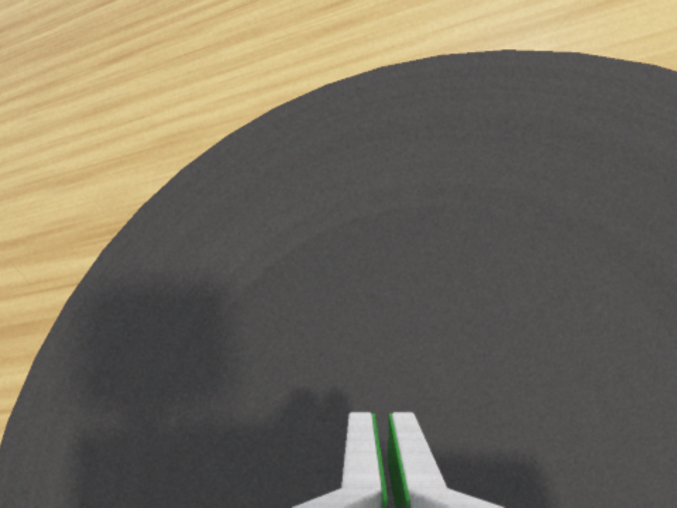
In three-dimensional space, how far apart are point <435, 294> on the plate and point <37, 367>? 5.6 inches or so.
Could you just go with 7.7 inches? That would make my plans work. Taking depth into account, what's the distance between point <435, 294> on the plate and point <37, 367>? ~5.6 inches
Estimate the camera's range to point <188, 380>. The camera is 6.8 inches from point <188, 380>.
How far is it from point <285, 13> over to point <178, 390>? That's roughly 8.3 inches.
